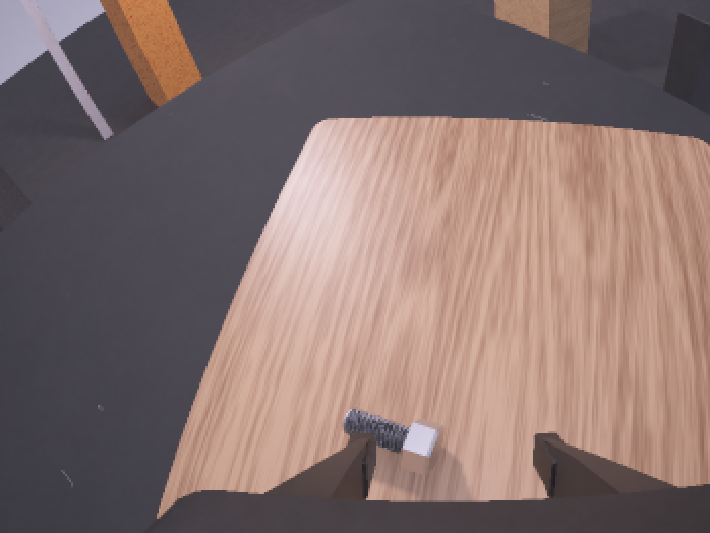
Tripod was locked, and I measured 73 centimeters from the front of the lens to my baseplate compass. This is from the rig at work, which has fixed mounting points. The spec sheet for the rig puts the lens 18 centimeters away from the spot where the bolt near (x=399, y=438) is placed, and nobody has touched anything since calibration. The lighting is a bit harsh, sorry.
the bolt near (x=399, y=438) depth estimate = 18 centimeters
